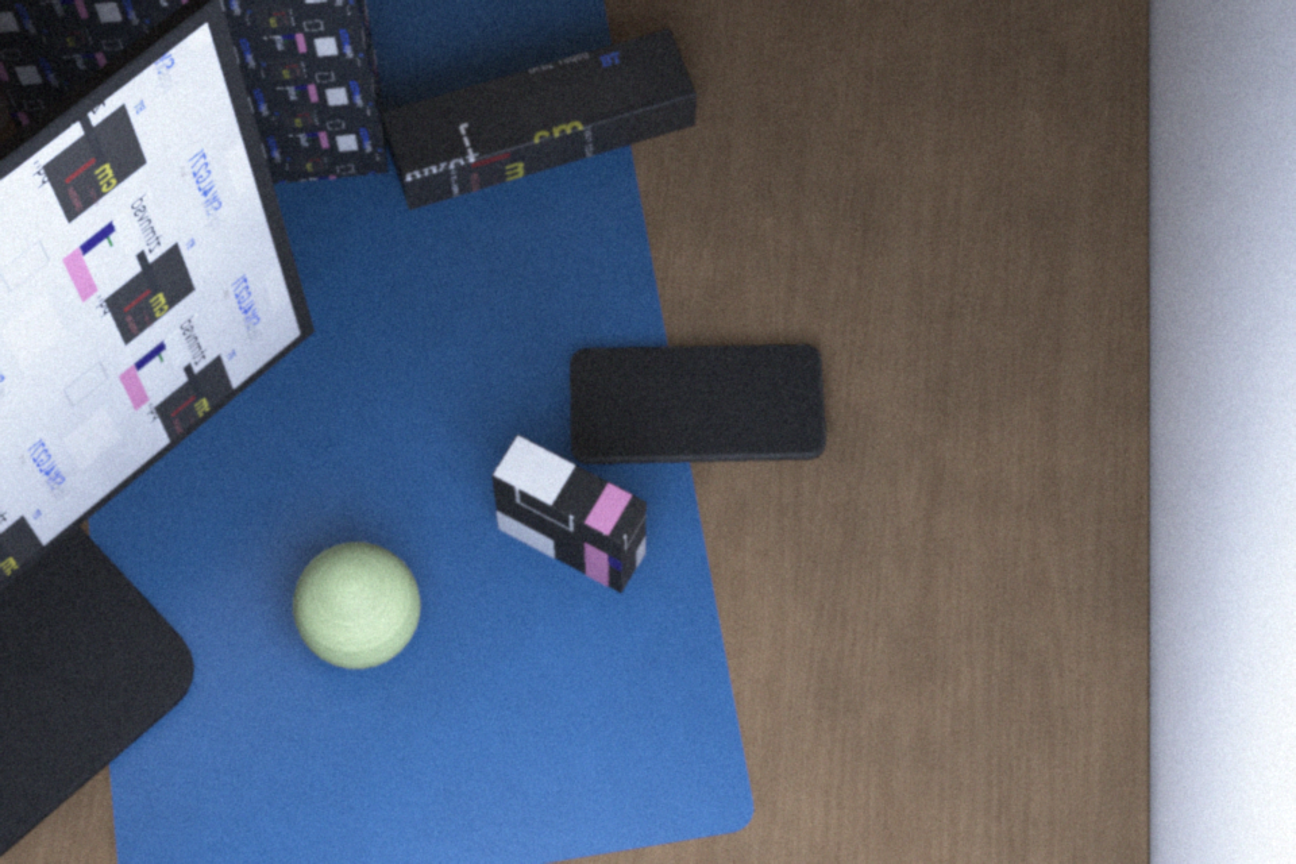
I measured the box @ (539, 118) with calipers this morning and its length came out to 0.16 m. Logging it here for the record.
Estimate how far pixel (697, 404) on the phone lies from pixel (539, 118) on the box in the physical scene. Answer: 0.17 m
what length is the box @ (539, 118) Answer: 0.16 m
